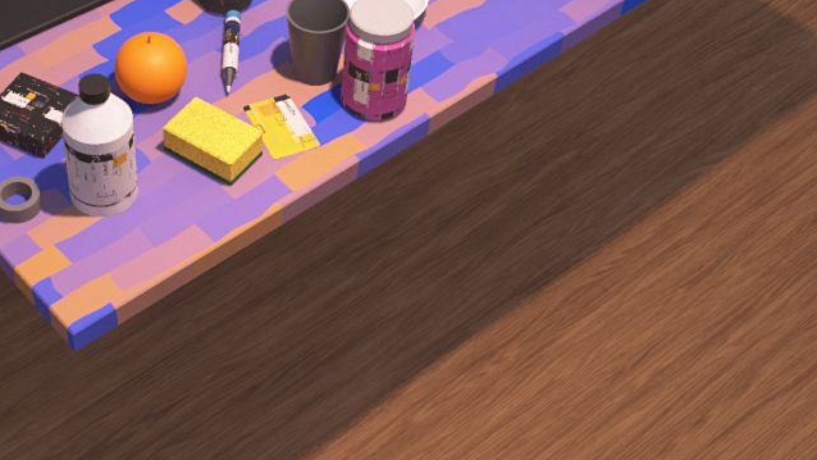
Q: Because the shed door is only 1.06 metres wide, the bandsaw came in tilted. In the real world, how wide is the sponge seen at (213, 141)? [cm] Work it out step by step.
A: Distance ≈ 153.1 cm
Endpoints: (197, 168), (227, 113)
Apparent size = √((227 - 197)² + (168 - 113)²) = 63 px
Focal length ≈ 1470 px
Real size = distance × apparent size / focal length = 153.1 × 63 / 1470 = 6.6 cm
